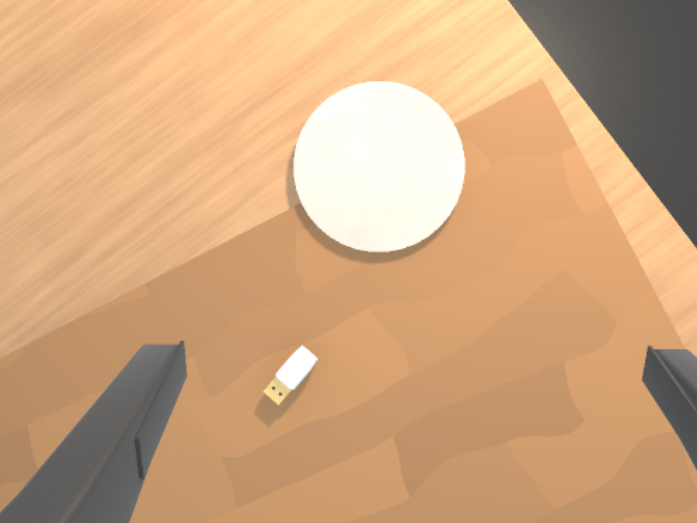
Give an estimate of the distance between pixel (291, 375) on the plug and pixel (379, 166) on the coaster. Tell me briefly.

Just about 131 mm.

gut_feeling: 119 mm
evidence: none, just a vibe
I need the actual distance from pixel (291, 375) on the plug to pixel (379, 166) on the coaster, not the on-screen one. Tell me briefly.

About 131 mm, straight-line.

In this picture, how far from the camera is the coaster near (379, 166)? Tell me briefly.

421 mm.

